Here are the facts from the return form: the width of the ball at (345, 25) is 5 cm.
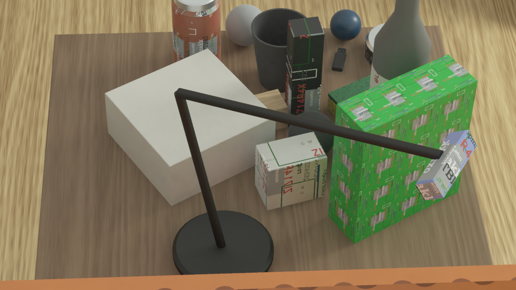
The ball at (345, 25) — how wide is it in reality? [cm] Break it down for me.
Real size: about 5.0 cm (from the question)
No estimate is needed, so the answer is 5.0 cm.
